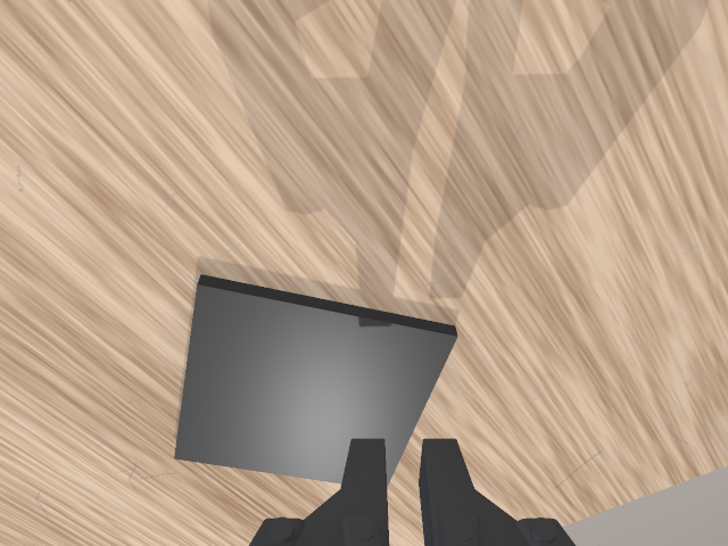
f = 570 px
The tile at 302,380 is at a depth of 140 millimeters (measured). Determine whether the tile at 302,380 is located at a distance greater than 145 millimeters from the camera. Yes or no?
no

